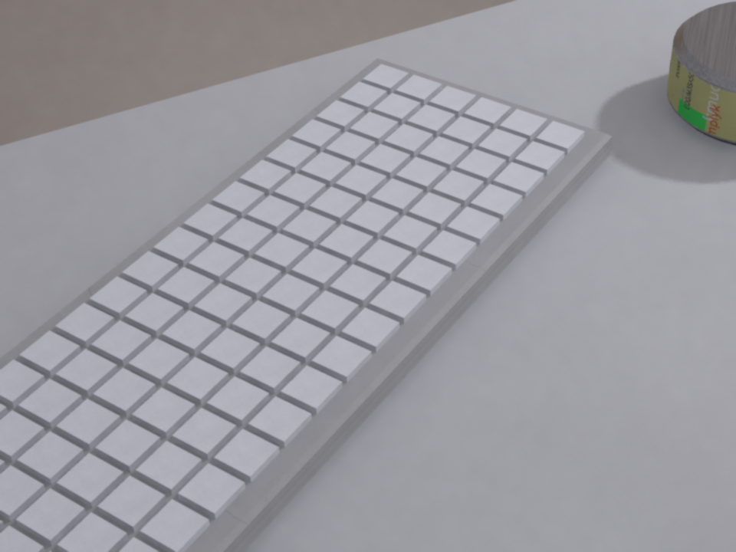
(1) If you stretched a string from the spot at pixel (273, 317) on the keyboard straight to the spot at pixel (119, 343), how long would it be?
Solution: 0.059 m
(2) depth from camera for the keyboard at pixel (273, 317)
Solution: 0.513 m
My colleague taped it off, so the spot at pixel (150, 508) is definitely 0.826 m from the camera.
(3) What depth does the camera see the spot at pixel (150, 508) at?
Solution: 0.826 m
